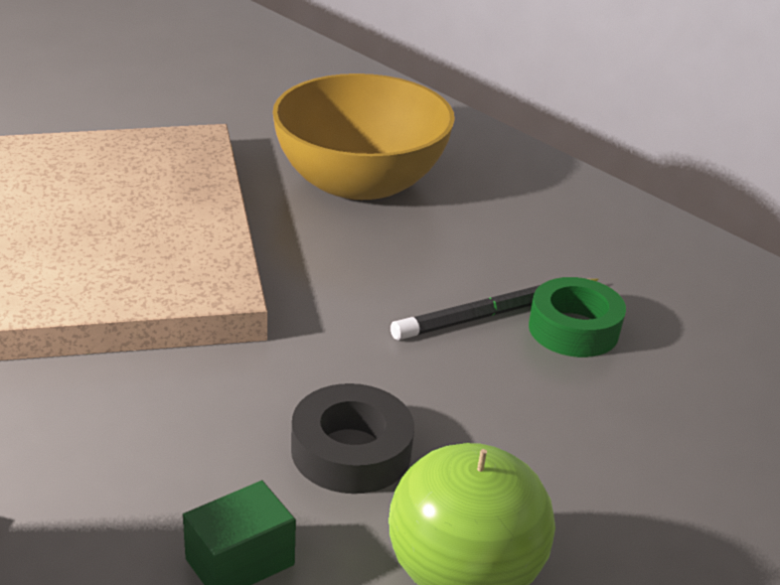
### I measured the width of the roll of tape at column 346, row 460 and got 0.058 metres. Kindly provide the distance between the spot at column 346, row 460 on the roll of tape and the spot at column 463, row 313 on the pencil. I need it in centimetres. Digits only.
15.1

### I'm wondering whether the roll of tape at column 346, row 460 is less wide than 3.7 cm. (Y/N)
N

